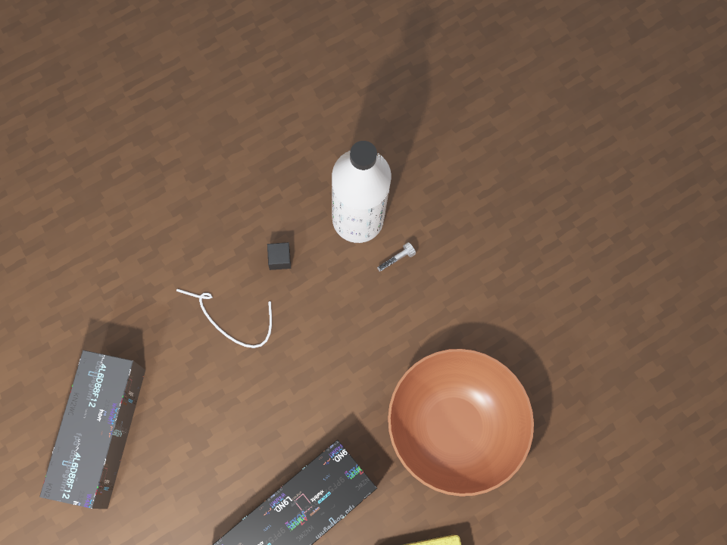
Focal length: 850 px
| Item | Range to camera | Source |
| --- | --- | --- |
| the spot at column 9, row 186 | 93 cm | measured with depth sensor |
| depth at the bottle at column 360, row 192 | 79.8 cm |
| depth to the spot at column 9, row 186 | 93 cm |
